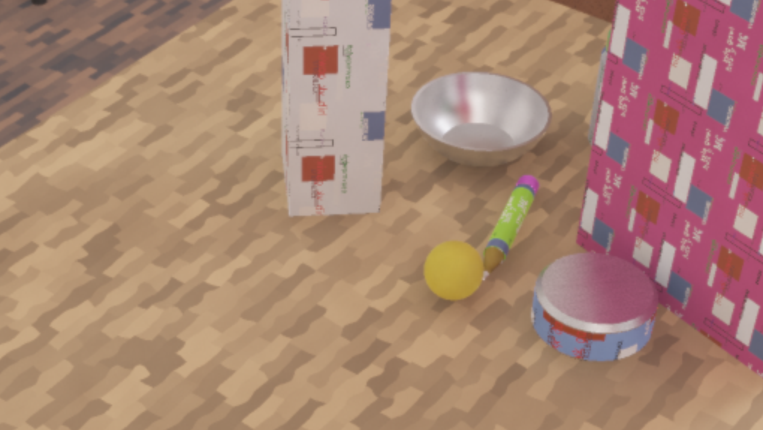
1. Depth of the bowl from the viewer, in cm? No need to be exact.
128 centimetres
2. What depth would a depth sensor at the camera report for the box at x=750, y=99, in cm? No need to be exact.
97 centimetres
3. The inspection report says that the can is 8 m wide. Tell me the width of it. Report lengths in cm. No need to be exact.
I think there's been a mix-up: it looks like 8 centimetres, not 8 m.
